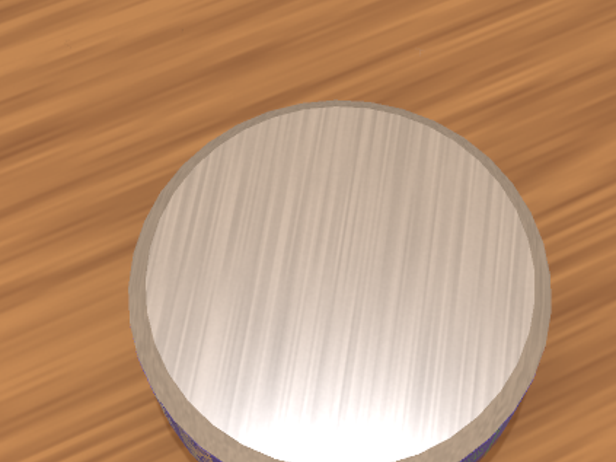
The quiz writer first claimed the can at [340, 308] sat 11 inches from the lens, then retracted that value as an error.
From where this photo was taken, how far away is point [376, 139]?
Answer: about 9.1 inches
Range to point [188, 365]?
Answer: about 8.3 inches
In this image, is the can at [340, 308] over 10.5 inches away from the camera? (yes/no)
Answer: no
